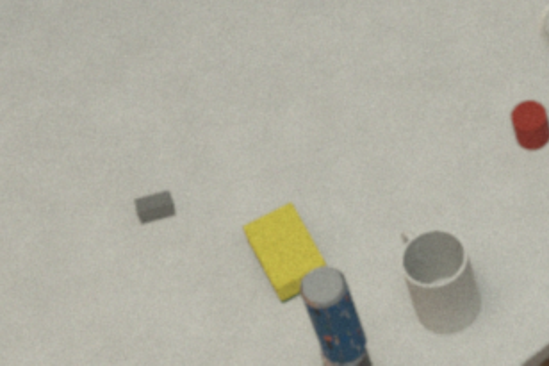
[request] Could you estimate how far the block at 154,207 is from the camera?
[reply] Seen from the camera, the block at 154,207 lies at a depth of 3.86 meters.
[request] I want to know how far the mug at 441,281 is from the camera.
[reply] The depth of the mug at 441,281 is 3.77 meters.
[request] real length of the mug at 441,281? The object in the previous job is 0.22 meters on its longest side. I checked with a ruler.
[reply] Along its longest axis, the mug at 441,281 measures 0.13 meters.
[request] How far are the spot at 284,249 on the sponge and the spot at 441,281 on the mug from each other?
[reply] As the crow flies, the spot at 284,249 on the sponge to the spot at 441,281 on the mug is 0.19 meters.
